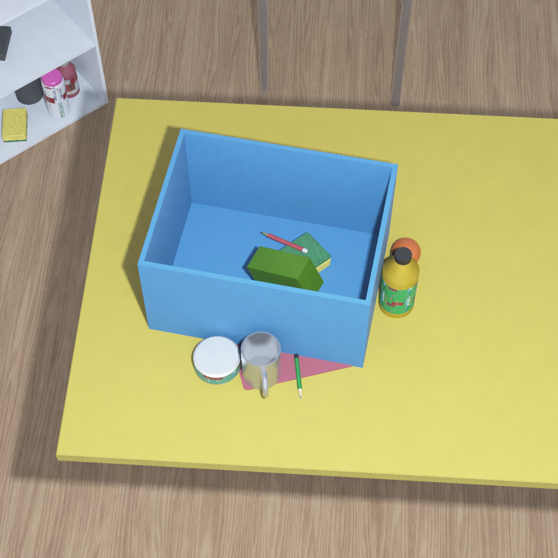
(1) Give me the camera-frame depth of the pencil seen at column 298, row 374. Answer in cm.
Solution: 225 cm
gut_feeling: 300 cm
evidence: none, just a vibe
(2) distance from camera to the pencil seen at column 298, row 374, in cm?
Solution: 225 cm
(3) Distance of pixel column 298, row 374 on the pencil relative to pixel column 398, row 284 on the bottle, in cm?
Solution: 24 cm
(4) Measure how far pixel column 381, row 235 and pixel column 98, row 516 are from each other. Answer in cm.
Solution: 118 cm
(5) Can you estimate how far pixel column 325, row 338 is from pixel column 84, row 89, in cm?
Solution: 170 cm
